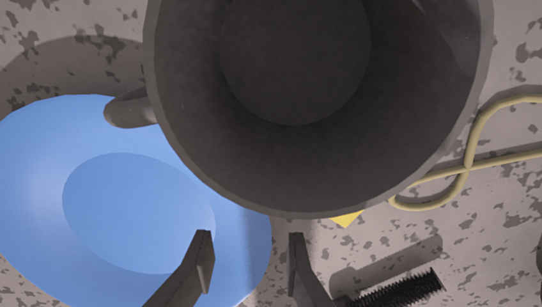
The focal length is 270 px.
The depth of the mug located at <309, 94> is 16.2 cm.
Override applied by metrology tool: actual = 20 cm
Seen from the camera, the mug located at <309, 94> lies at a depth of 20 cm.
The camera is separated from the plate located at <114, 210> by 25.1 cm.
